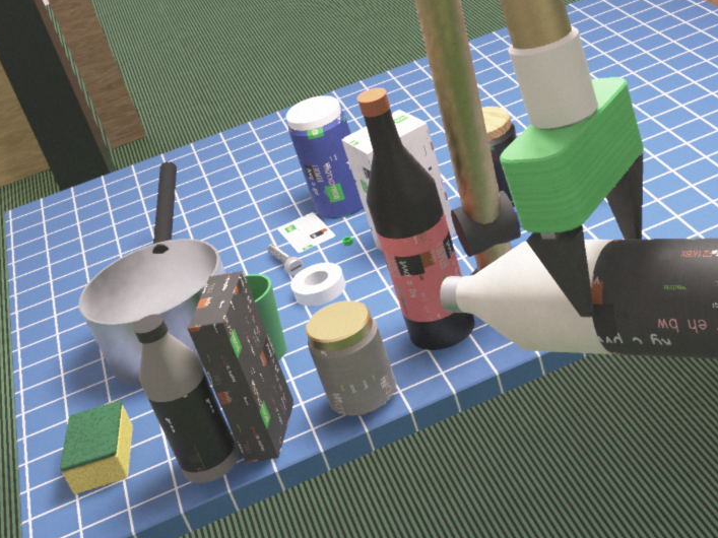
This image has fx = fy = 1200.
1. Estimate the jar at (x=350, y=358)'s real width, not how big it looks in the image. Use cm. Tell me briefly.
Close to 7.2 centimetres.
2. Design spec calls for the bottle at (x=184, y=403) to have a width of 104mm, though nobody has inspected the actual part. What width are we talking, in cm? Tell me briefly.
Somewhere near 5.8 centimetres.
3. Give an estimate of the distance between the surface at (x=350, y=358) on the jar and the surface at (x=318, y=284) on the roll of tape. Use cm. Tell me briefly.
The distance is about 26.3 centimetres.
